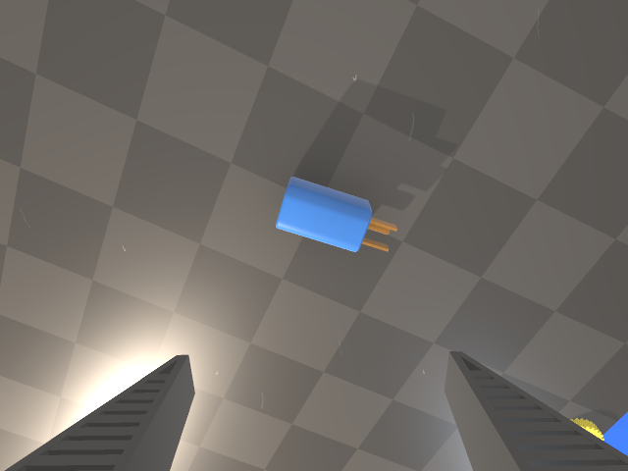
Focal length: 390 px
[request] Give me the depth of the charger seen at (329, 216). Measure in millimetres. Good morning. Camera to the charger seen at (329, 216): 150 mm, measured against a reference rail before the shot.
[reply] 150
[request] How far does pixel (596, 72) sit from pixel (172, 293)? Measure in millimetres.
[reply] 203
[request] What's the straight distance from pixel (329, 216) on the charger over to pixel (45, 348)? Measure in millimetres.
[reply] 173
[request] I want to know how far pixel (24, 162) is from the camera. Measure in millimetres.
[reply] 169
